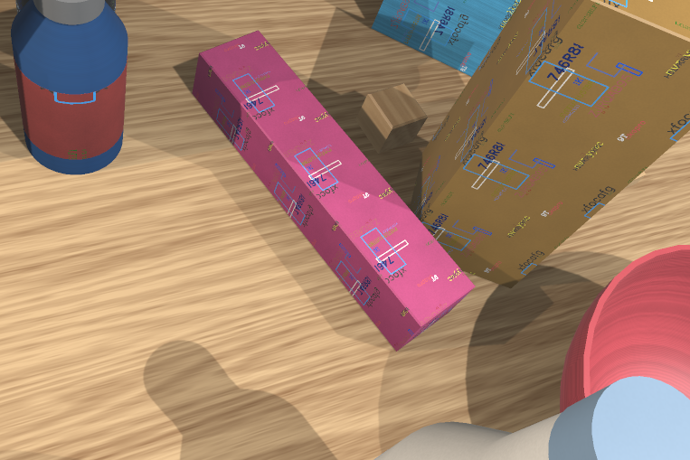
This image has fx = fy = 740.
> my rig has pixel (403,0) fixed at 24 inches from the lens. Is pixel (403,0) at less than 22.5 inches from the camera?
no
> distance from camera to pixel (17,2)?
roughly 19.3 inches
